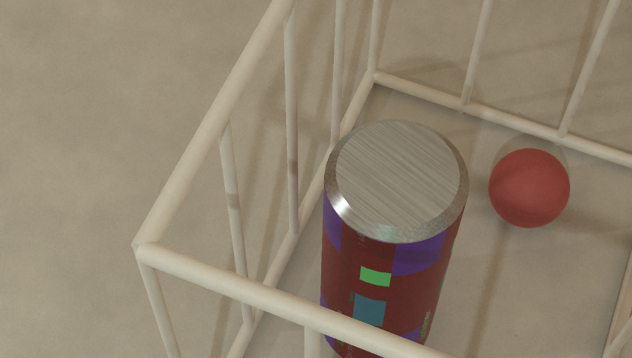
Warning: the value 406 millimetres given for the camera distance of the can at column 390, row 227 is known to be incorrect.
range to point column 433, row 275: 376 millimetres
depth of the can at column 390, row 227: 339 millimetres
